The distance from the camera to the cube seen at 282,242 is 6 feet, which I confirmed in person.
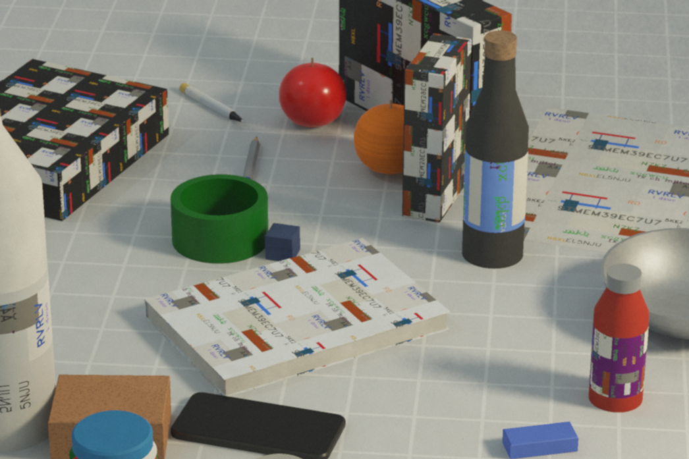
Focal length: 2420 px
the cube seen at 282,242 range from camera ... 6 feet
